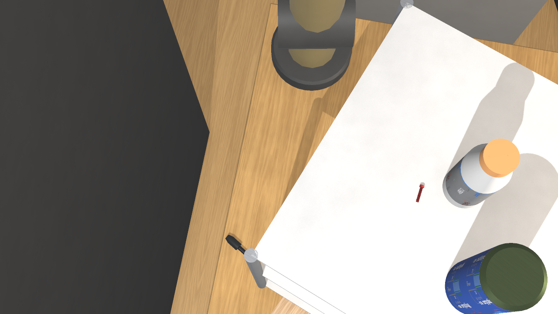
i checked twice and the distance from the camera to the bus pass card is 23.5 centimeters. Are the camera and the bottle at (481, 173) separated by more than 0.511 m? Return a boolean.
True

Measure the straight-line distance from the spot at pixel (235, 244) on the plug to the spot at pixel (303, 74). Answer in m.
Around 0.277 m.

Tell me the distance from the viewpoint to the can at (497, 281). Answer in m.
The camera is 0.571 m from the can at (497, 281).

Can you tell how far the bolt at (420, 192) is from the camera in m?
It's about 0.72 m away.

